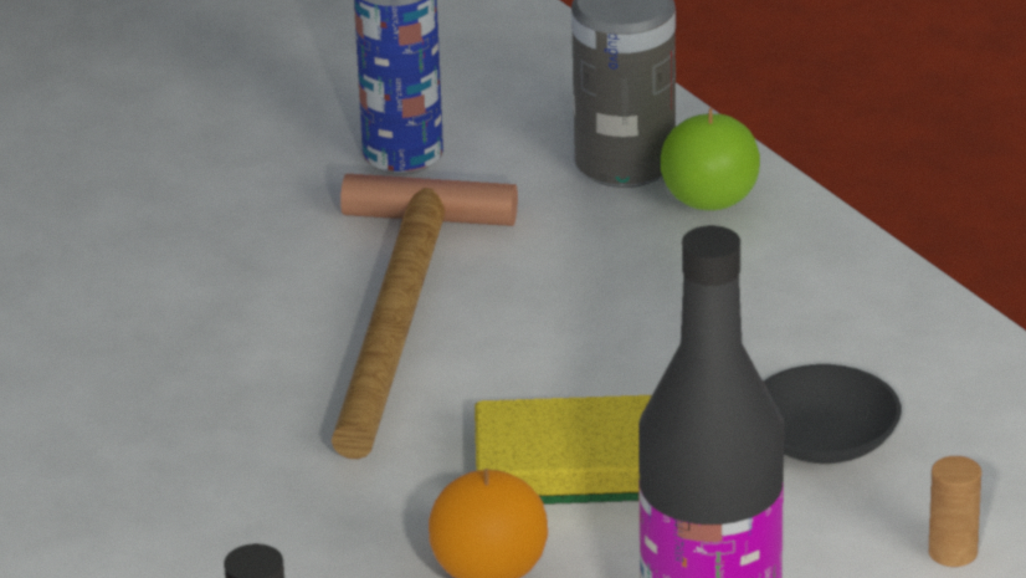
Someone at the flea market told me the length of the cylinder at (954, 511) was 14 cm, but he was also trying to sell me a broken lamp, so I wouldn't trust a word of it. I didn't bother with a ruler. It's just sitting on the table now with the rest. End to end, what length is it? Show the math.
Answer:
Depth ≈ 237.4 cm
Edges: (952, 566), (957, 455)
Size in pixels = √((957 − 952)² + (566 − 455)²) = 111 px
Focal length ≈ 4200 px
True size = depth × size in pixels ÷ focal length = 237.4 × 111 ÷ 4200 = 6.3 cm
